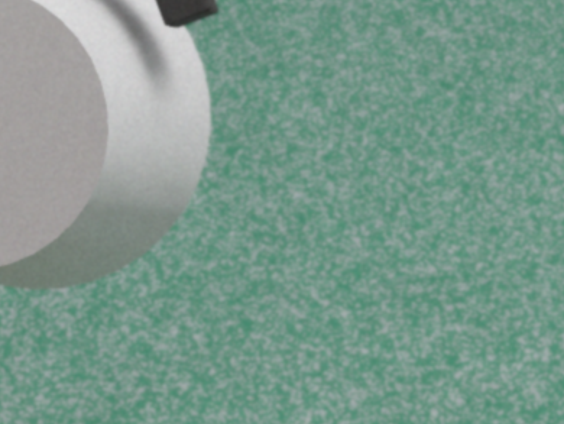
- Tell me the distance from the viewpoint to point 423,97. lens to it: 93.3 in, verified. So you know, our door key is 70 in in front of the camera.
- 93.3 in
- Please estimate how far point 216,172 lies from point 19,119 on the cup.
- approx. 69.8 in
